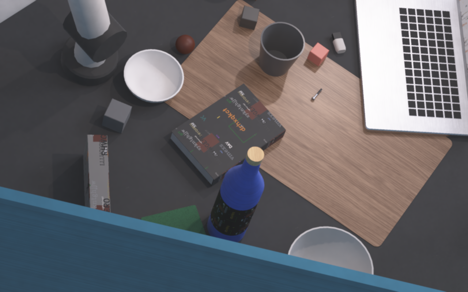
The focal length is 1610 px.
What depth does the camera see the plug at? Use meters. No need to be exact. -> 3.3 m
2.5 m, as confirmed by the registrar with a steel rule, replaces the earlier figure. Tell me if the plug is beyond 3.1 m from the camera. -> No
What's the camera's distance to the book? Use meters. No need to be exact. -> 2.4 m
